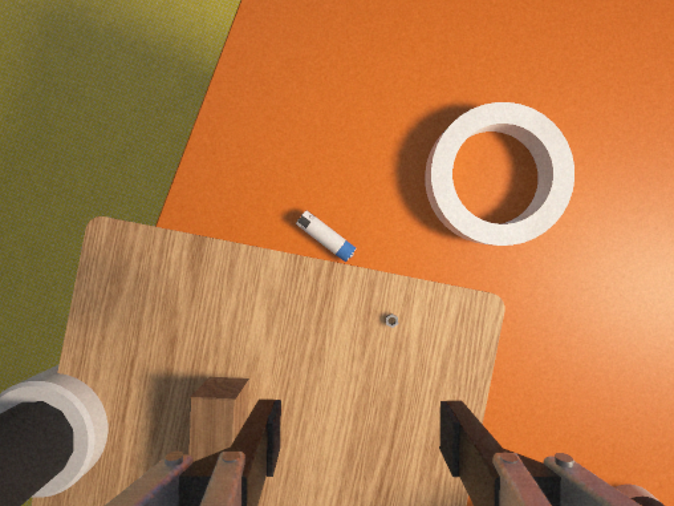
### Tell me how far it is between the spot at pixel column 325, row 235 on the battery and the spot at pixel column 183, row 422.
19.1 centimetres.

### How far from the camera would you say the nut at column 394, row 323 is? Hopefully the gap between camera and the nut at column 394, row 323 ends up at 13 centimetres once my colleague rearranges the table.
32.3 centimetres.

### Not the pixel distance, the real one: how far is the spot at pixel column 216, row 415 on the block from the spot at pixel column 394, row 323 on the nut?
14.7 centimetres.

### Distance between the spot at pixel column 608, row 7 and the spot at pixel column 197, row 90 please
91.9 centimetres.

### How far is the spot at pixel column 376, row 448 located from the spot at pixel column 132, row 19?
113.9 centimetres.

